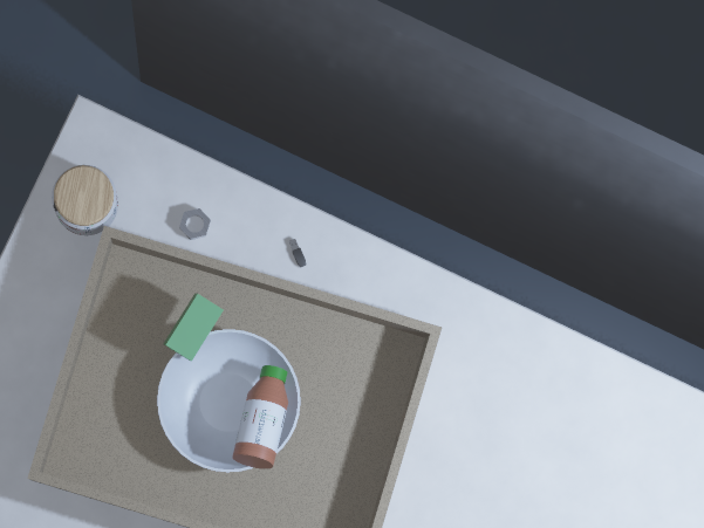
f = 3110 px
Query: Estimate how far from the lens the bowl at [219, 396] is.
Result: 358 cm
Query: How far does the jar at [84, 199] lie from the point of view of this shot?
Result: 350 cm
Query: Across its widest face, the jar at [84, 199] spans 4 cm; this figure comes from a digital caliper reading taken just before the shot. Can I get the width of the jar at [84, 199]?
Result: 4 cm
